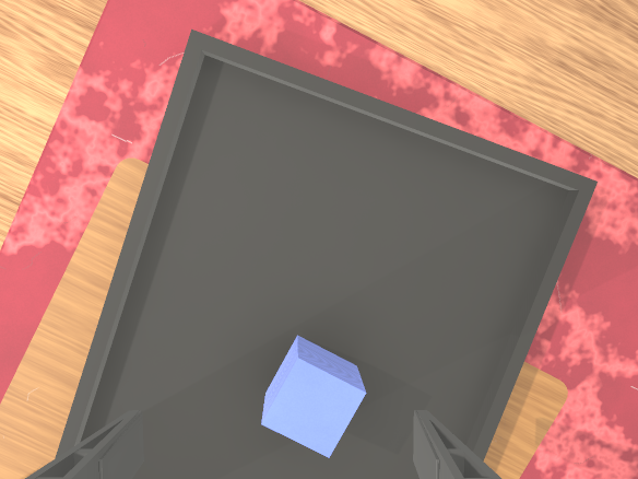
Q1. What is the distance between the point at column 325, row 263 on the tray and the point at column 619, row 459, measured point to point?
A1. Around 20.3 cm.

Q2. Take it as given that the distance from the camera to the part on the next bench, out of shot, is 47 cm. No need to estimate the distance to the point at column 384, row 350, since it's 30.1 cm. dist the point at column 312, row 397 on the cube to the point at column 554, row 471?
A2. Around 17.2 cm.

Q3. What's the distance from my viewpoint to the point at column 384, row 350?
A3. 30.1 cm.

